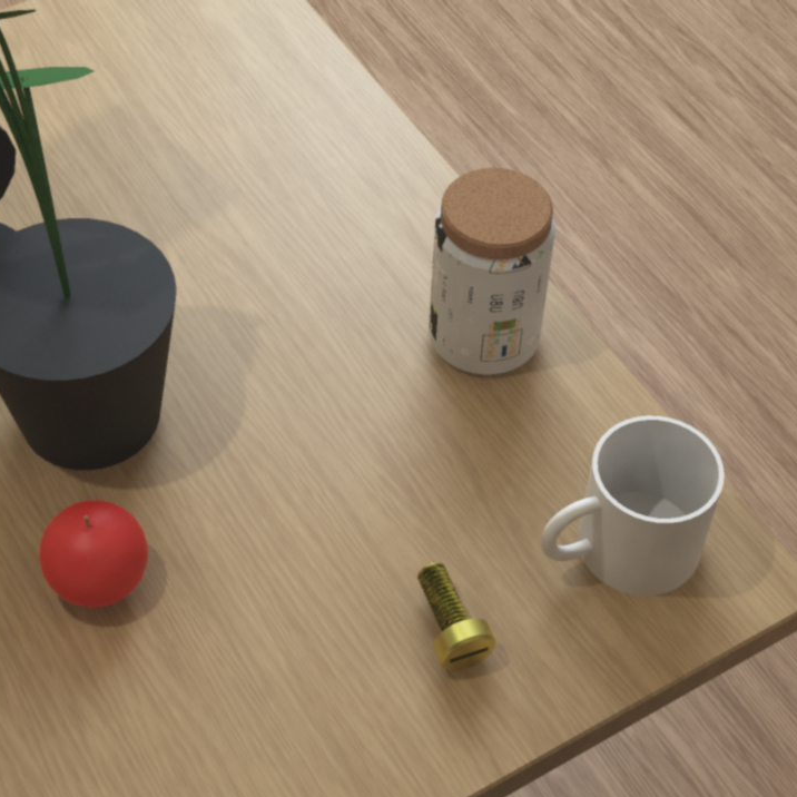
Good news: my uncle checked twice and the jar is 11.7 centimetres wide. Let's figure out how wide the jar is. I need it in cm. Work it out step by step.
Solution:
Physical size ≈ 11.7 cm (your figure)
No estimate is needed, so the answer is 11.7 cm.
